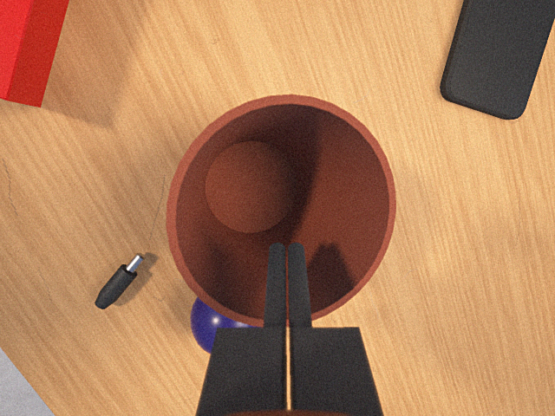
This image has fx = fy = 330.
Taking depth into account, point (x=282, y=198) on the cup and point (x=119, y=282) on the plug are 0.102 metres apart.
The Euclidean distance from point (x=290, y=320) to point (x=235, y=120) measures 0.066 metres.
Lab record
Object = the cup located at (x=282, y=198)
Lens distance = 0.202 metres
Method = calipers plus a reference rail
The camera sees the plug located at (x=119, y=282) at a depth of 0.181 metres.
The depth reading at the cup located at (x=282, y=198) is 0.202 metres.
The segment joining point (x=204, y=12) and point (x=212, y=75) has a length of 0.032 metres.
